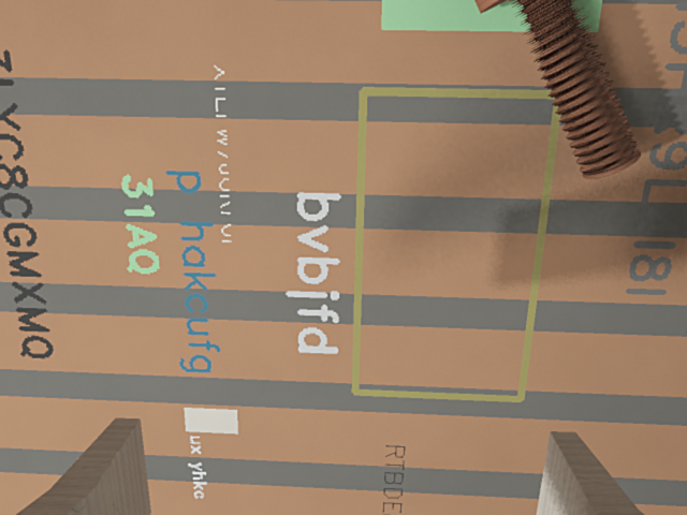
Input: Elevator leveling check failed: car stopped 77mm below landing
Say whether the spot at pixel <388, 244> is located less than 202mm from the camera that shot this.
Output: yes
